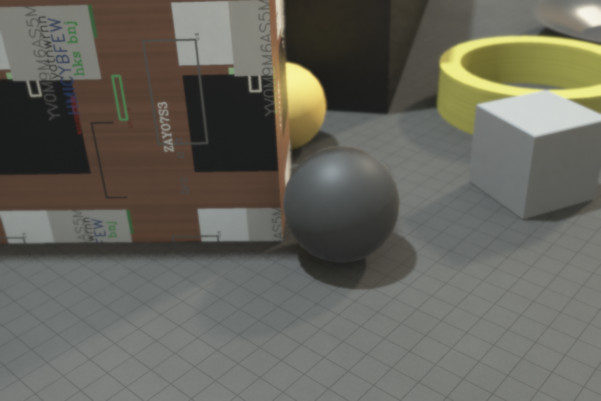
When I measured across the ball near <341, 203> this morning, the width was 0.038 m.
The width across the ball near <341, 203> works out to 0.038 m.
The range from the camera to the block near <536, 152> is 0.243 m.
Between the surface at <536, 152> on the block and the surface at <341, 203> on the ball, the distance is 0.08 m.
